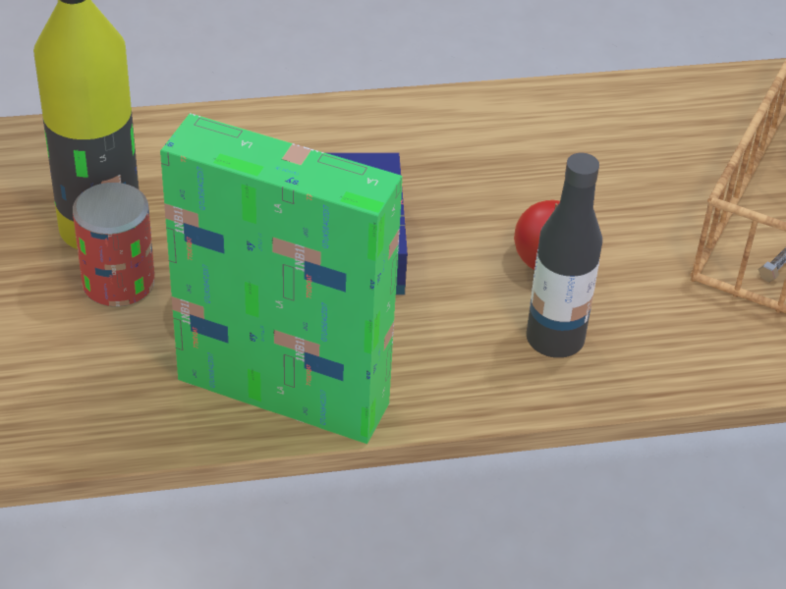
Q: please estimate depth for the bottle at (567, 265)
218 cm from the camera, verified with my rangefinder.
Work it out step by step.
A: Distance ≈ 218.0 cm (as stated)
So the depth is 218.0 cm.
